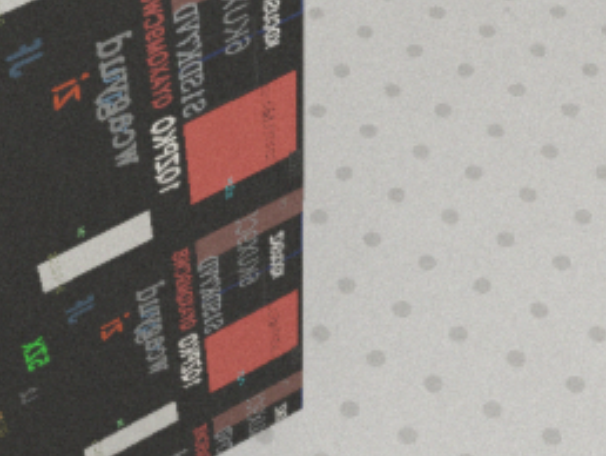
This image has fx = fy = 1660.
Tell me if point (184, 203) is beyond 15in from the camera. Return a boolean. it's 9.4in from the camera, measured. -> False
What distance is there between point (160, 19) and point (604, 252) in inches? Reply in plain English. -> I get 6.3in.
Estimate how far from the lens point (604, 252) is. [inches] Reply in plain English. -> The depth is 13.3in.
